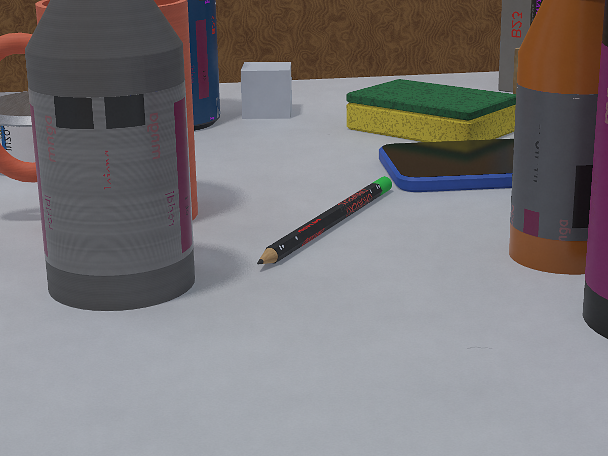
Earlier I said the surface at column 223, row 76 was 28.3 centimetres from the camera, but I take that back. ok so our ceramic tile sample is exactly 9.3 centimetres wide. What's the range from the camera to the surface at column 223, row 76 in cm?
114.5 cm
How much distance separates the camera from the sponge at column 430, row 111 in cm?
66.5 cm
